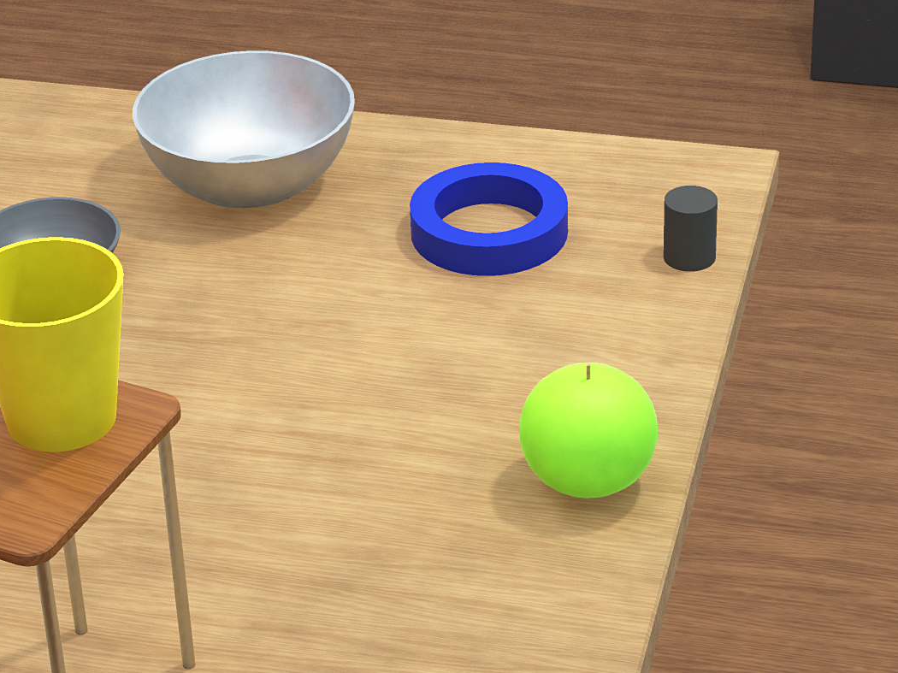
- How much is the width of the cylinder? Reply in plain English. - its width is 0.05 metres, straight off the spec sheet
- The width of the cylinder is 0.05 metres.
